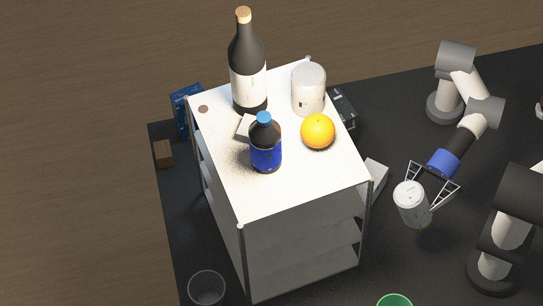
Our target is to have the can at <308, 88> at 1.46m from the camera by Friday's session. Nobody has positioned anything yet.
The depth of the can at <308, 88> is 1.8m.
